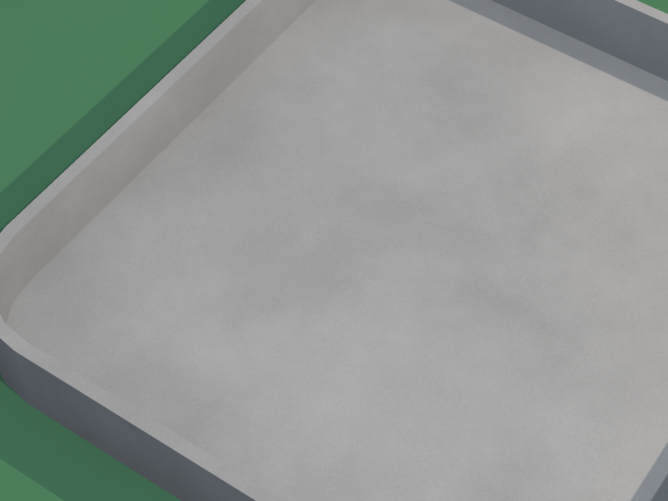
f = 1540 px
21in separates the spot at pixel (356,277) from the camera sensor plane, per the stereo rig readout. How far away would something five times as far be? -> It works out to 105in.
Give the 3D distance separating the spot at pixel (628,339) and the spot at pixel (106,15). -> It comes to 9.7in.
